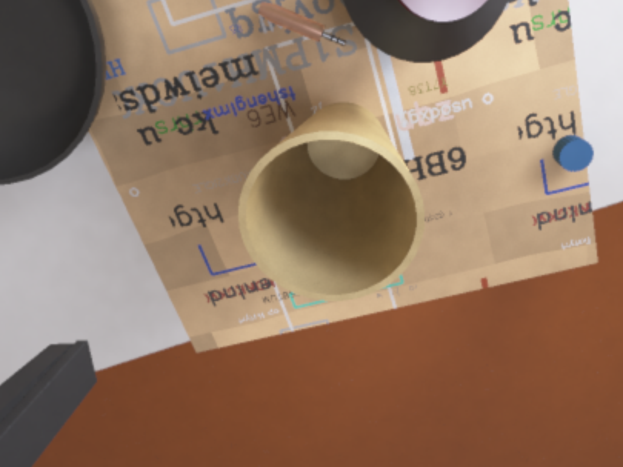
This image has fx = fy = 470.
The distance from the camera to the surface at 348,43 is 0.256 metres.
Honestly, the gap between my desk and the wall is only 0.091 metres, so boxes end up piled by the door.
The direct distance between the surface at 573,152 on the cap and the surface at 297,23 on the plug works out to 0.173 metres.
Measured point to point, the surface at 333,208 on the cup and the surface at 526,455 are 1.321 metres apart.
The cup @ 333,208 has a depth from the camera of 0.256 metres.
